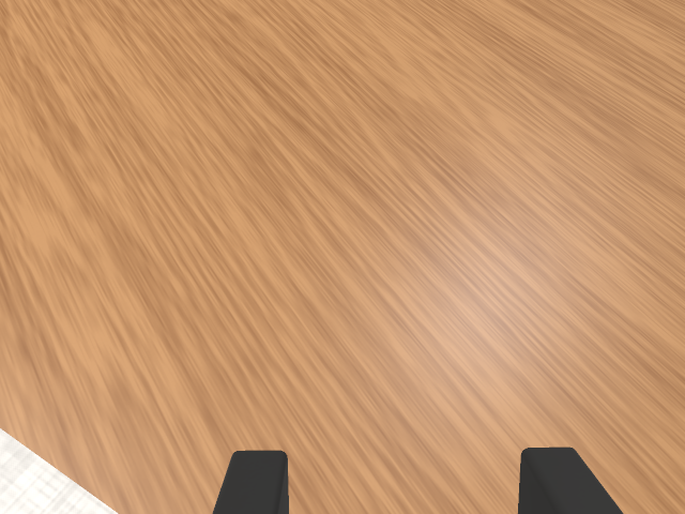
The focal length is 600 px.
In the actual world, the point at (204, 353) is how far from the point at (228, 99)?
13 cm.

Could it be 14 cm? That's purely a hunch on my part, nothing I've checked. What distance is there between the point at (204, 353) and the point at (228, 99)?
13 cm.

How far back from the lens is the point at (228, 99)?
26.4 cm.

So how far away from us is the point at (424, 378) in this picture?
18.1 cm.

